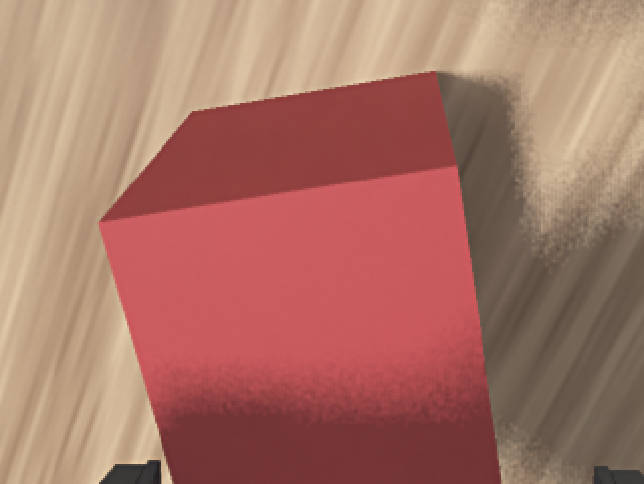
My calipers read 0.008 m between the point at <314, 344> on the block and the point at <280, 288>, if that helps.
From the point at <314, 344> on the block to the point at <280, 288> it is 0.008 m.
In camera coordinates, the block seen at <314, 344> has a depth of 0.119 m.
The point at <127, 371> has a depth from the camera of 0.187 m.
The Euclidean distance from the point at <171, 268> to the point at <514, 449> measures 0.096 m.
